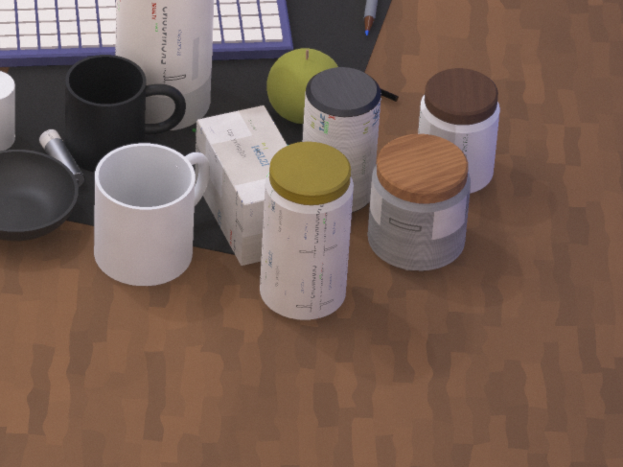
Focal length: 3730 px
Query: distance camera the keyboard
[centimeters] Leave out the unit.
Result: 349
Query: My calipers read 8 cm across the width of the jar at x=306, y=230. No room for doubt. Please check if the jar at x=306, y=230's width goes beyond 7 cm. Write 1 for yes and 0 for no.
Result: 1
